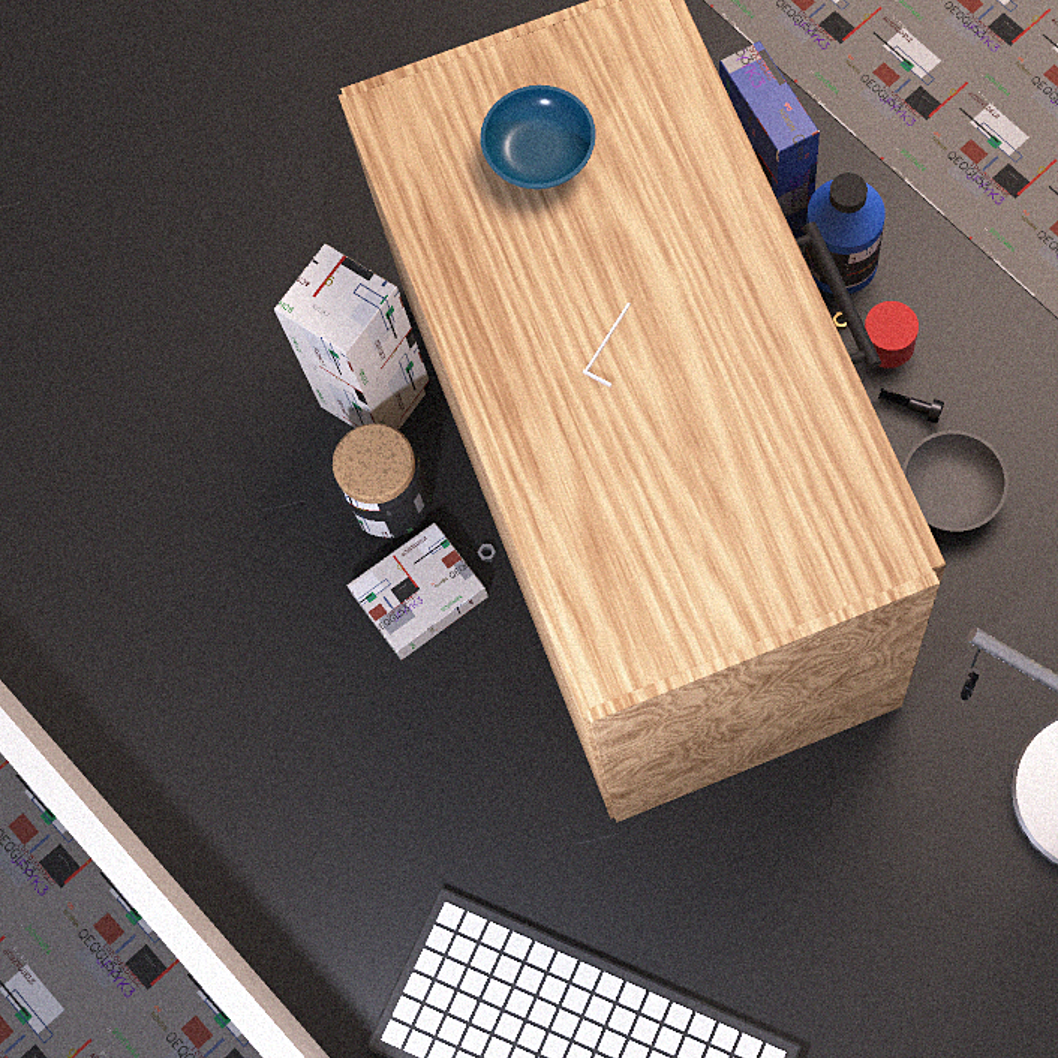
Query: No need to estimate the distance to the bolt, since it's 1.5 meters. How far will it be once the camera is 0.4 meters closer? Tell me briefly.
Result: Going by the figure you gave, it's 1.1 meters.
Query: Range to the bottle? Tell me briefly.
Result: Depth: 1.46 meters.
